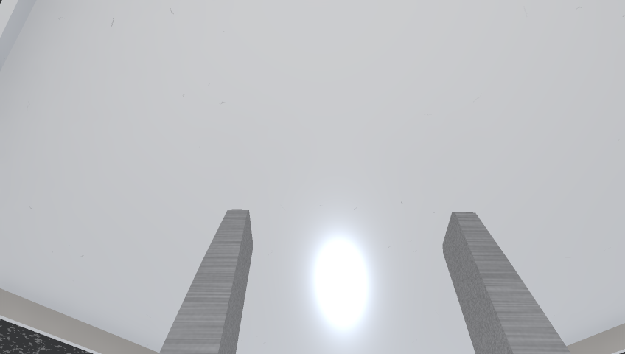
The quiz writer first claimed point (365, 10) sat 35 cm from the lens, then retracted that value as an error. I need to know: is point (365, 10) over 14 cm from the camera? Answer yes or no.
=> No
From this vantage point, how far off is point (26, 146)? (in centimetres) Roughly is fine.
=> Roughly 14 cm
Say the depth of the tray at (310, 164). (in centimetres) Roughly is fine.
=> Roughly 14 cm
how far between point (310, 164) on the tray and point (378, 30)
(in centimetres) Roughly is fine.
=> Roughly 5 cm
